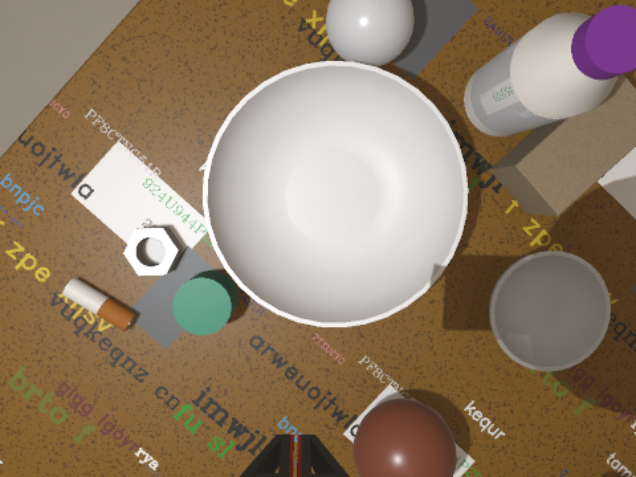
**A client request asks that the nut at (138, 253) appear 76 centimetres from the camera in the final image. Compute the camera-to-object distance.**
36.8 centimetres.

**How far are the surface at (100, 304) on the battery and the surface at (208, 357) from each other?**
8.4 centimetres.

